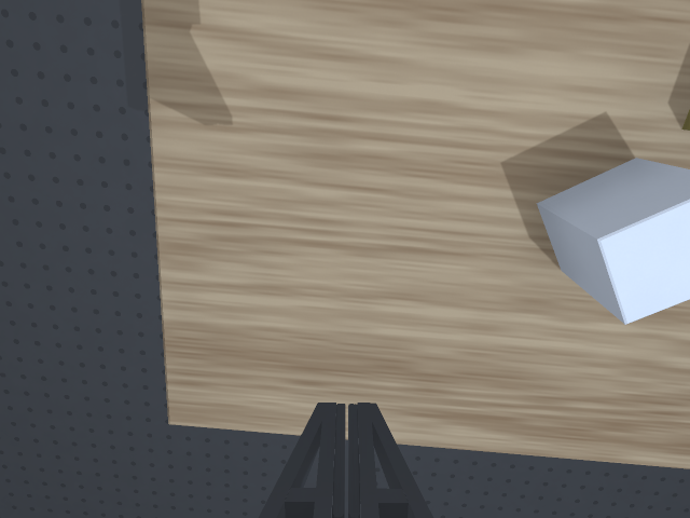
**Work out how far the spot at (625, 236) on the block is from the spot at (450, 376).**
5.2 inches

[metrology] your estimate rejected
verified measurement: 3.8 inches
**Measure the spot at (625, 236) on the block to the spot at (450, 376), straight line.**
3.8 inches

